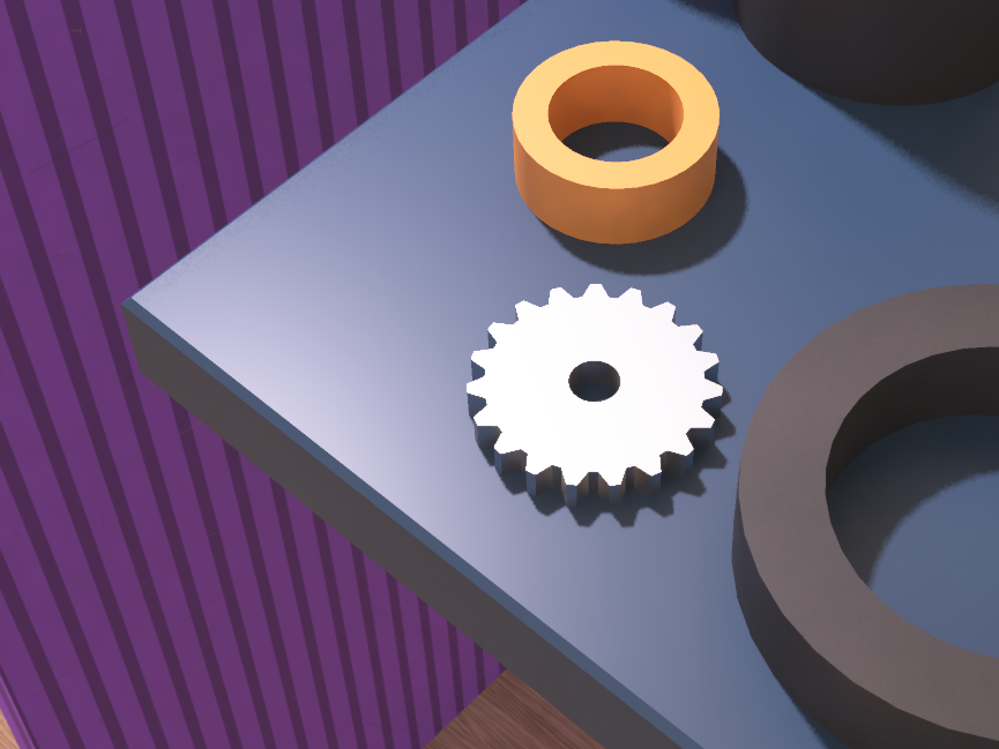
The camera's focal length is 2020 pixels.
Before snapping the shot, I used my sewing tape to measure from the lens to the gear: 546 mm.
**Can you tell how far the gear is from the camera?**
546 mm

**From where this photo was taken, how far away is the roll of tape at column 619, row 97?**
622 mm

